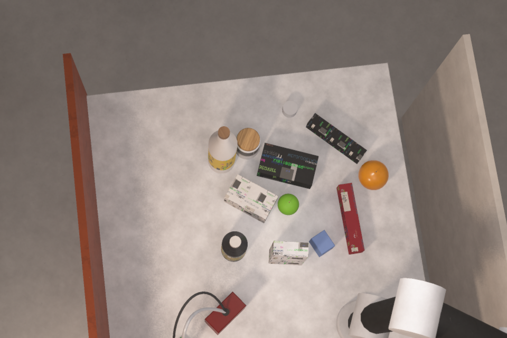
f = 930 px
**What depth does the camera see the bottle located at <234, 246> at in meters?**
Close to 2.42 m.

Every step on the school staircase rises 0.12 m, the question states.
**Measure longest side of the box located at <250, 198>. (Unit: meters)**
About 0.13 m, I think.

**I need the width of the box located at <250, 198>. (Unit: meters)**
Just about 0.08 m.

